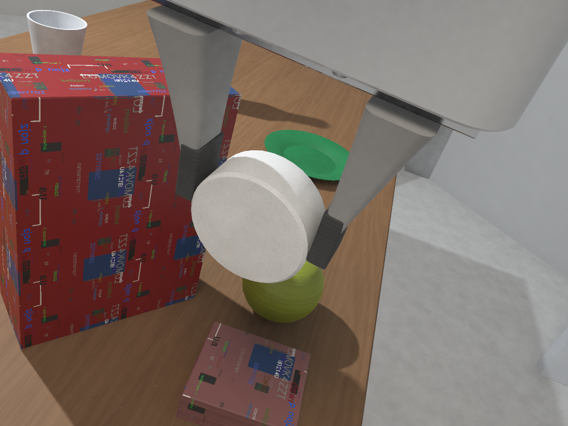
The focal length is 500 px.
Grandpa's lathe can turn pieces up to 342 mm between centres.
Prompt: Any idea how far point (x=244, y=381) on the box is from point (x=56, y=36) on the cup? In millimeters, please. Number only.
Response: 578

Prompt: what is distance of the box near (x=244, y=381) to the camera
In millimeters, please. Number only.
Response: 373

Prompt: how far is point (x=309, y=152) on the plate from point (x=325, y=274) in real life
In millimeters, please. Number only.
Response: 283

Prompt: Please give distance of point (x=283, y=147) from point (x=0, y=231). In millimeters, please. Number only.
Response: 467

